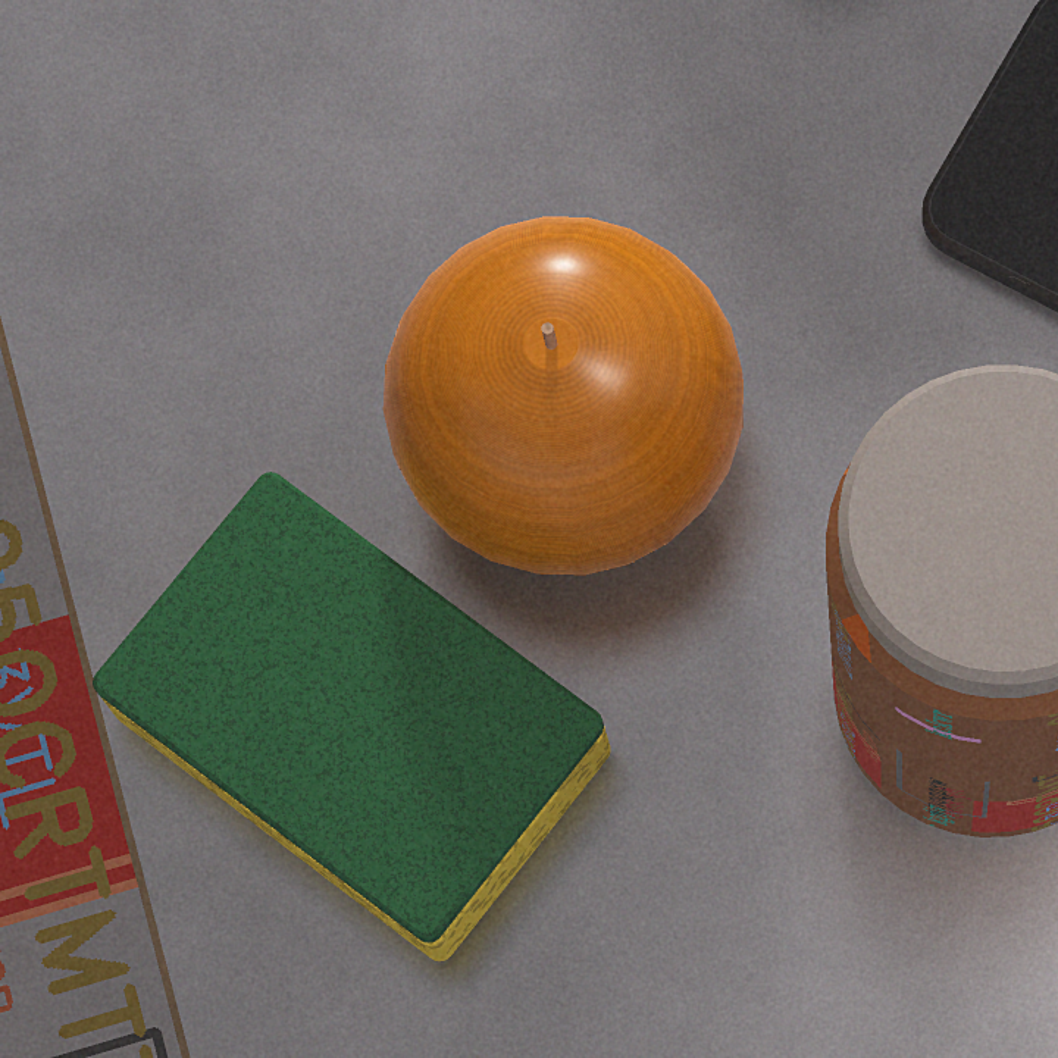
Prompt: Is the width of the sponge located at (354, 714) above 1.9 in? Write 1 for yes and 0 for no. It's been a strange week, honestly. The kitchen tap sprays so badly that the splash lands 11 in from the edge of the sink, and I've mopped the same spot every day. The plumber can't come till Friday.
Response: 1

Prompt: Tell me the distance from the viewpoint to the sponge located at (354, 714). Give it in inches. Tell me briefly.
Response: I'd estimate 35.3 in.

